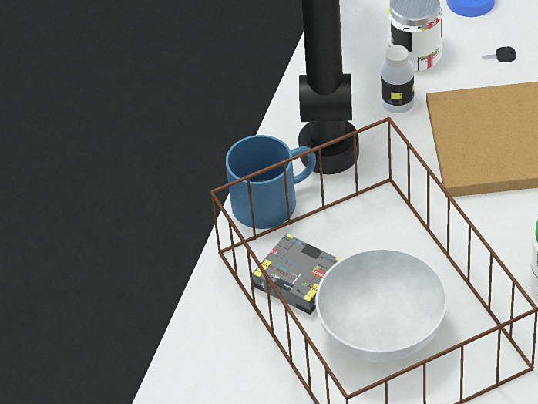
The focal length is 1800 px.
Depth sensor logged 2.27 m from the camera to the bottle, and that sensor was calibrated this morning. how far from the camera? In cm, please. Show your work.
Depth ≈ 227.0 cm (as stated)
There's nothing to calculate: the depth is 227.0 cm.
